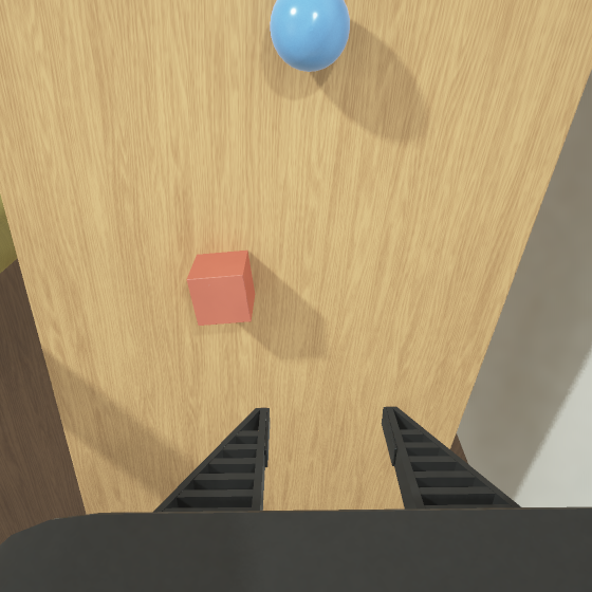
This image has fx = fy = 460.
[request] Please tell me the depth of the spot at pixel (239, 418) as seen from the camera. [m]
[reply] 0.571 m
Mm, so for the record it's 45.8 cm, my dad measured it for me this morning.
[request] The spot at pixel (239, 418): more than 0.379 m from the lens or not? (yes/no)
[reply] yes
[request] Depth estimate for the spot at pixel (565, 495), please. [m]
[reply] 0.562 m
